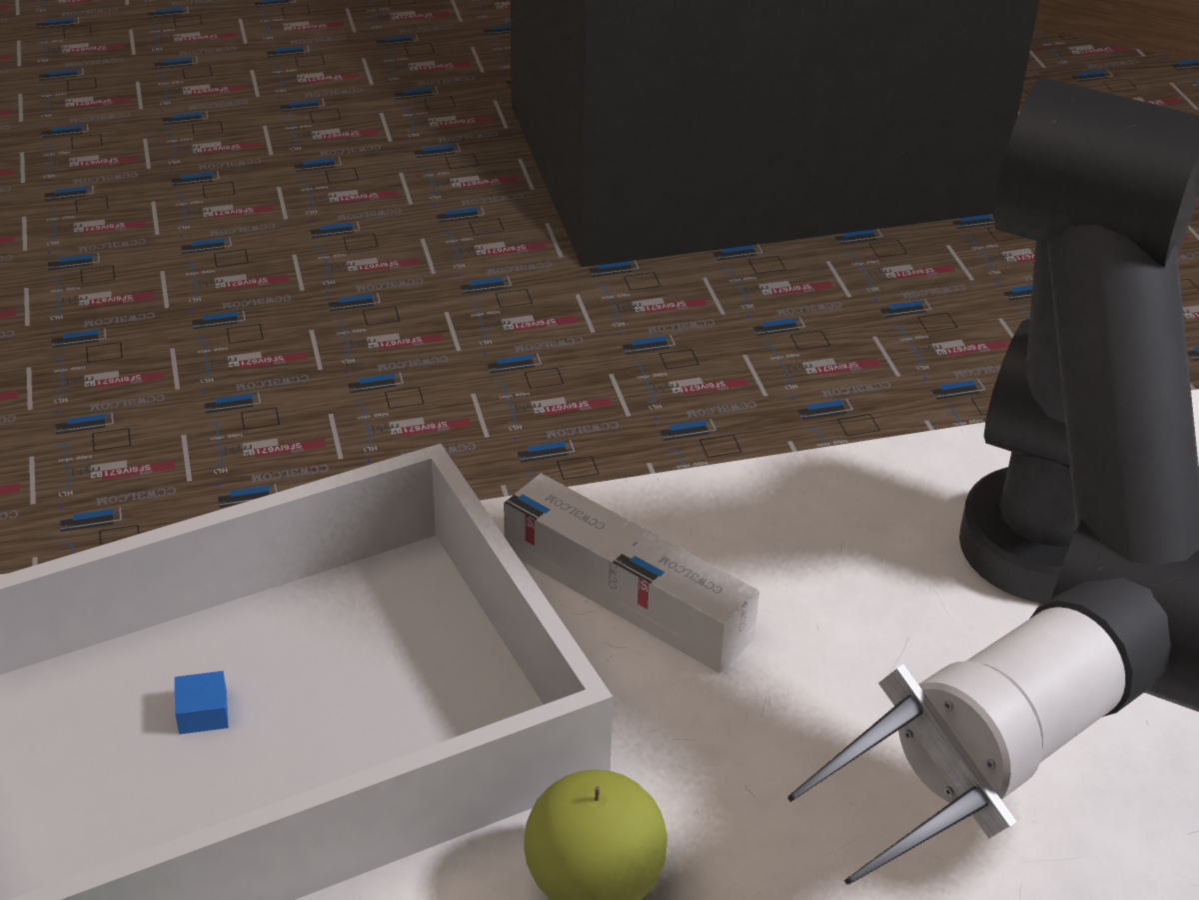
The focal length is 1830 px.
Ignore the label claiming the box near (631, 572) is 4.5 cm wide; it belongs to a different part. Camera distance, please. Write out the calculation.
Actual size ~ 6.0 cm
Edges: (607, 608), (651, 532)
Apparent size = sqrt((651 - 607)**2 + (608 - 532)**2) = 88 px
Depth = focal length * actual size / apparent size = 1830 * 6.0 / 88 = 124.8 cm
